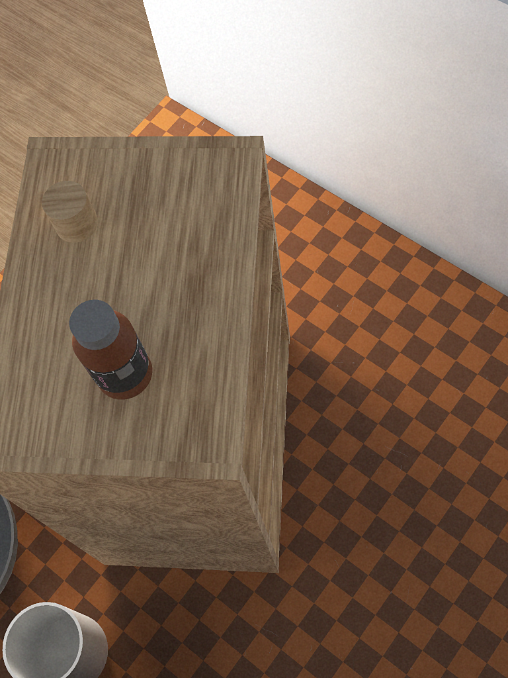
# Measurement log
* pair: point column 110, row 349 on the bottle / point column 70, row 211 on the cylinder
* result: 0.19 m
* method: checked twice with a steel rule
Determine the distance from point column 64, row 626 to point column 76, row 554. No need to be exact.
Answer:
Roughly 0.1 m.
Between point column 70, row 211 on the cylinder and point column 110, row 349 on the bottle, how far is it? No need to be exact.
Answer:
0.19 m.
